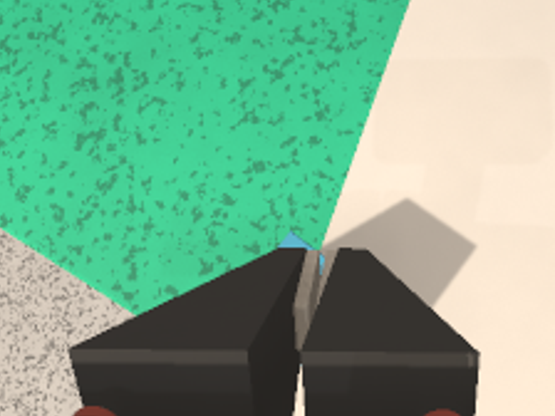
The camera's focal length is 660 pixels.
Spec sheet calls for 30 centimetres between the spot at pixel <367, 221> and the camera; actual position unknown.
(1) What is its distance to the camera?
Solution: 23.1 centimetres
